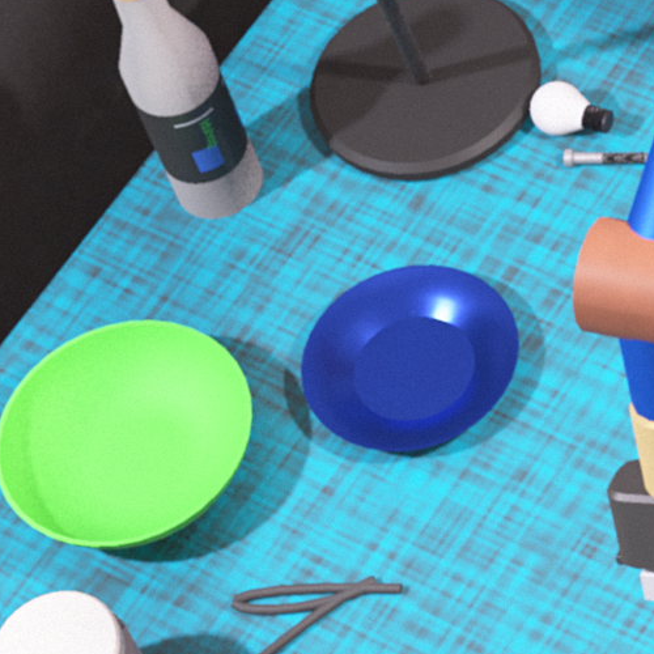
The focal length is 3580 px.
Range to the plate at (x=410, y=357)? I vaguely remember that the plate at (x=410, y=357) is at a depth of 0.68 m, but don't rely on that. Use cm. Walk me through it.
Physical span ≈ 14.2 cm
Opposite edges: (310, 407), (509, 308)
Apparent span = √((509 - 310)² + (407 - 308)²) = 222 px
Depth = focal length · physical span / apparent span = 3580 · 14.2 / 222 = 229.0 cm
